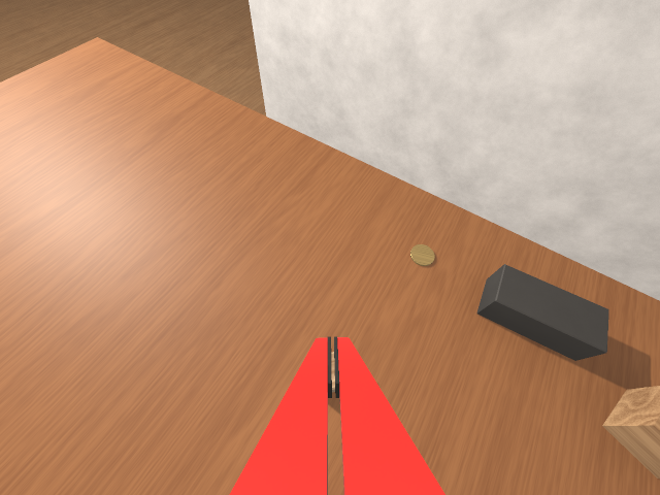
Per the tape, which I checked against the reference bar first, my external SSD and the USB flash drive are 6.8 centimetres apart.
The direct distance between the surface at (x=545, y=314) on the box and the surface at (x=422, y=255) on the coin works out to 9.4 centimetres.
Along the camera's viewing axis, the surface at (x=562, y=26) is 39.3 centimetres out.
